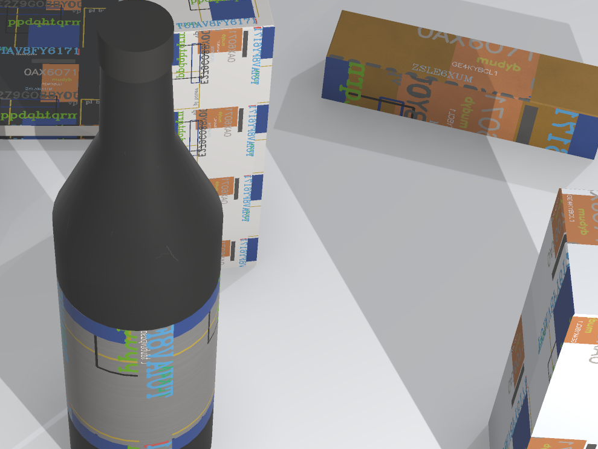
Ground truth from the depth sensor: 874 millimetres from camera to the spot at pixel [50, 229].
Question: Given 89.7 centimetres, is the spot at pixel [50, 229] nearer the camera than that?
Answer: yes

